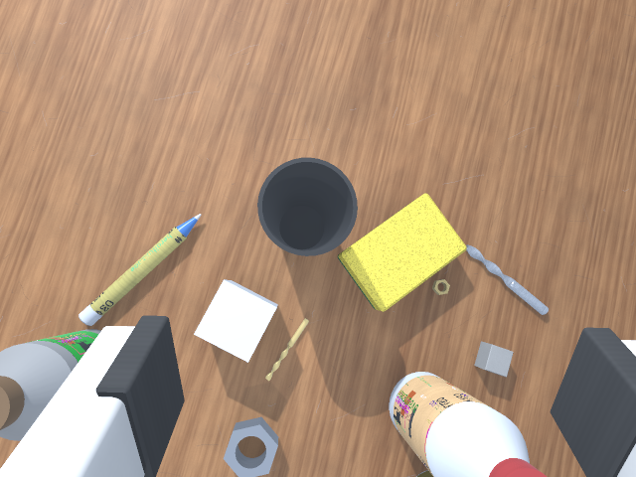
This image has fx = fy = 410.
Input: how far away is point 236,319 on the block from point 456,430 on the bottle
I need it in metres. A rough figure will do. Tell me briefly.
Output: They're about 0.17 metres apart.
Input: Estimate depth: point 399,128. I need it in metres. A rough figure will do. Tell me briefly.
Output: Around 0.4 metres.
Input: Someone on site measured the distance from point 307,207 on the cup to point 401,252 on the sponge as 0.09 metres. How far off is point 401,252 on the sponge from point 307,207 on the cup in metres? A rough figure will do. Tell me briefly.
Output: 0.09 metres
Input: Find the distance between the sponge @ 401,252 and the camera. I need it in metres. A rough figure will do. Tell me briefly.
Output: That's 0.34 metres.
